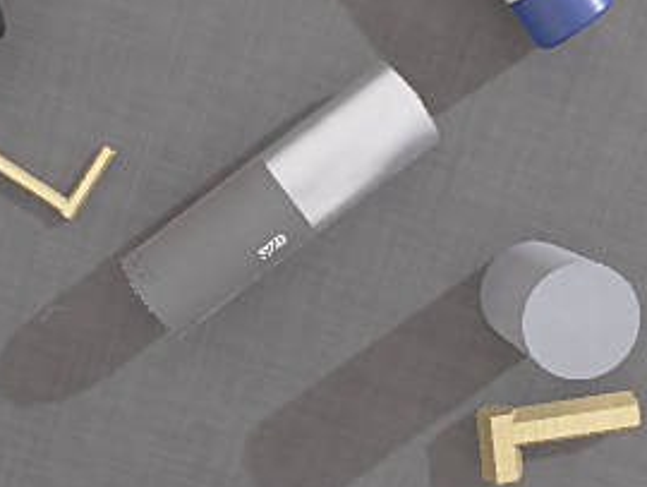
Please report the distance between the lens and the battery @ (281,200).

Close to 22.6 centimetres.

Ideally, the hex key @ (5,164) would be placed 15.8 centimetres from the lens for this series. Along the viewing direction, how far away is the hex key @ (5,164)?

23.6 centimetres or so.

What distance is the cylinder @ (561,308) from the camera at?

It's 22.2 centimetres away.

